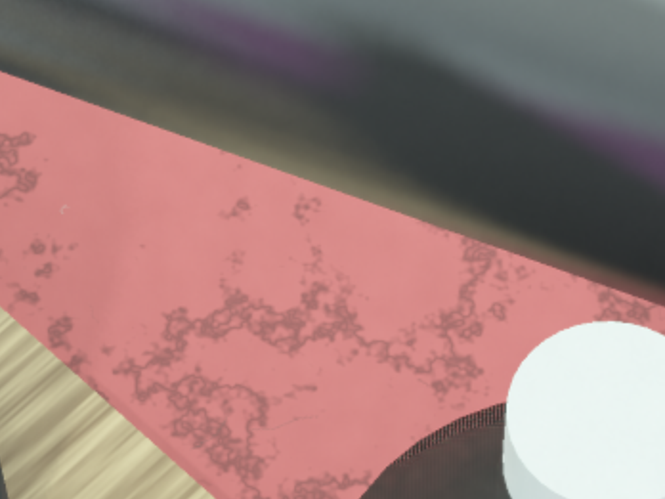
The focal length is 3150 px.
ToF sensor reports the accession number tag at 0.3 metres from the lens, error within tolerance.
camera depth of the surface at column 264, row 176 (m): 0.836
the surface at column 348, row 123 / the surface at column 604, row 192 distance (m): 0.047
